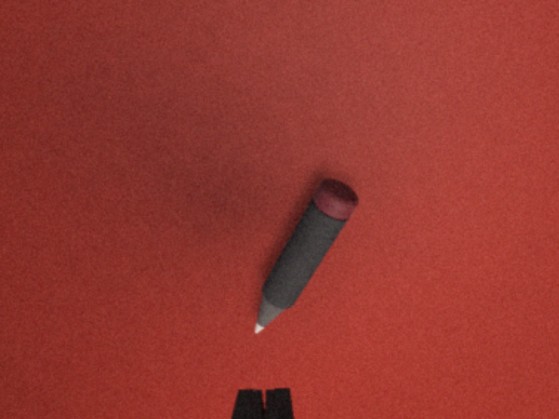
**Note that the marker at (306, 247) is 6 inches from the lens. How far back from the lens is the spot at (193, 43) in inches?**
Around 5.1 inches

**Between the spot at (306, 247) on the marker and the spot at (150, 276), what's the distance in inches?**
Around 2.9 inches

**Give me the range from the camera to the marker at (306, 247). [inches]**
6 inches

